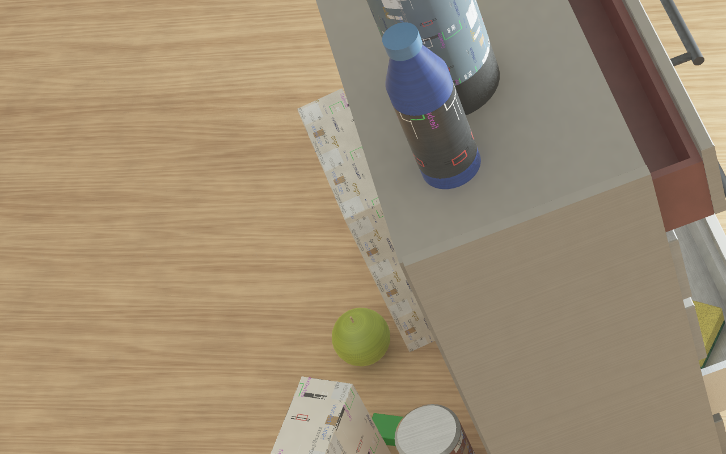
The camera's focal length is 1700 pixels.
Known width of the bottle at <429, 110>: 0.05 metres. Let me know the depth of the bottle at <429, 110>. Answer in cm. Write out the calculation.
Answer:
Physical size ≈ 5.0 cm, as given
Edge pixels: (397, 117), (456, 93)
Apparent size = √((456 - 397)² + (117 - 93)²) = 64 px
Distance = focal length · physical size / apparent size = 1700 · 5.0 / 64 = 132.8 cm
